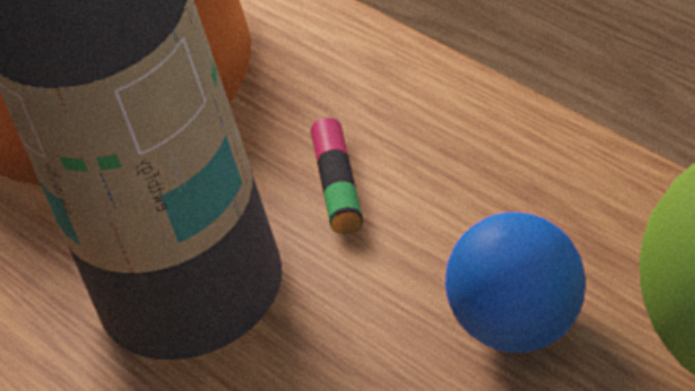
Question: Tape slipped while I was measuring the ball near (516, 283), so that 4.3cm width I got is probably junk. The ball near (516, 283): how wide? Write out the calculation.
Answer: Depth ~ 60.7 cm
Edges: (465, 232), (564, 331)
Apparent size = sqrt((564 - 465)**2 + (331 - 232)**2) = 140 px
Focal length ~ 2160 px
Actual size = depth * apparent size / focal length = 60.7 * 140 / 2160 = 3.9 cm
